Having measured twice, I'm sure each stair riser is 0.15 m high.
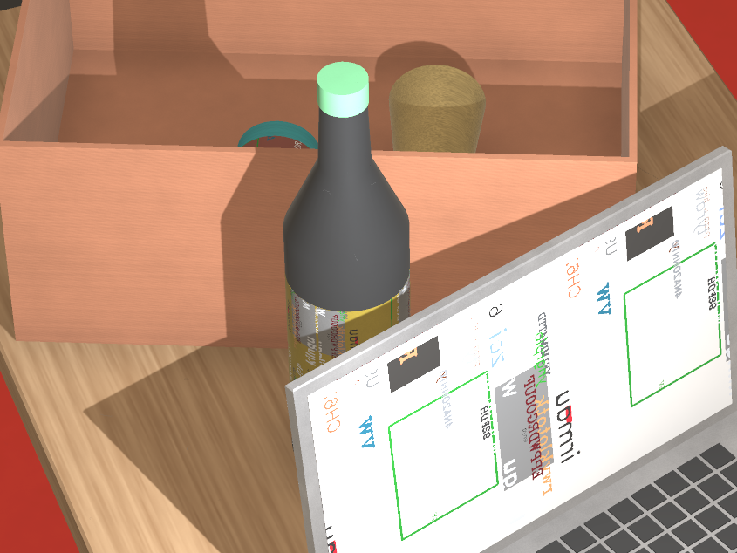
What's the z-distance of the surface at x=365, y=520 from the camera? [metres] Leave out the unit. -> 2.13
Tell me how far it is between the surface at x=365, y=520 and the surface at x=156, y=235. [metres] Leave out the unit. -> 0.28
